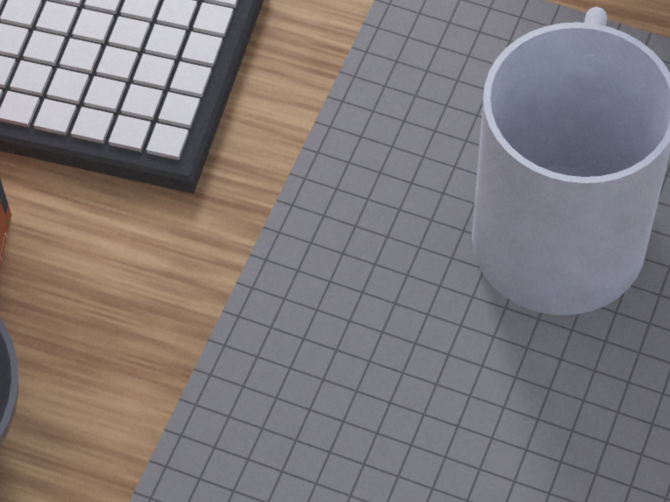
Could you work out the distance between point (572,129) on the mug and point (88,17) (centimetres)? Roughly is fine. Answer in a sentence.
Measured in 3D, the distance from point (572,129) on the mug to point (88,17) is 25 centimetres.
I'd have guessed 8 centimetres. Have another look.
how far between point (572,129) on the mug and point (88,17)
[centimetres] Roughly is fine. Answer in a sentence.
The 3D distance between point (572,129) on the mug and point (88,17) comes to 25 centimetres.
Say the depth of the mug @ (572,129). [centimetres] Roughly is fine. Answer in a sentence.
The mug @ (572,129) has a depth from the camera of 90 centimetres.
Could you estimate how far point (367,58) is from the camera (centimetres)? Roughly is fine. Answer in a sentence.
The camera is separated from point (367,58) by 97 centimetres.
